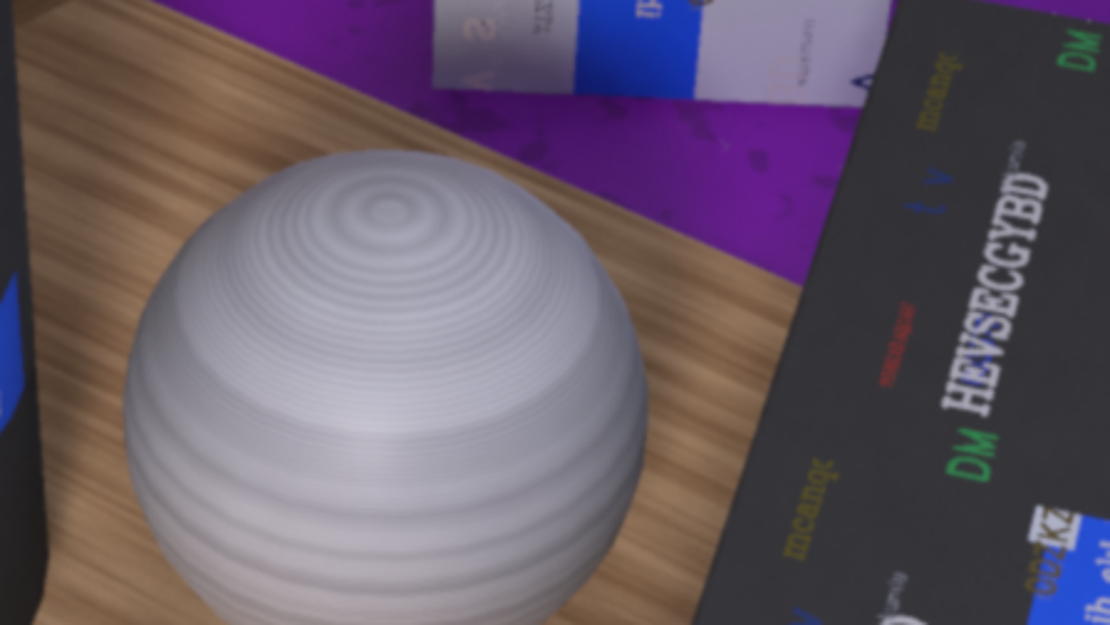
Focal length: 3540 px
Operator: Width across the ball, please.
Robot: ~0.065 m
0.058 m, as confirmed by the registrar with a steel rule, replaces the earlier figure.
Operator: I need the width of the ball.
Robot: 0.058 m
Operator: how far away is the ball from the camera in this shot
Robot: ~0.373 m
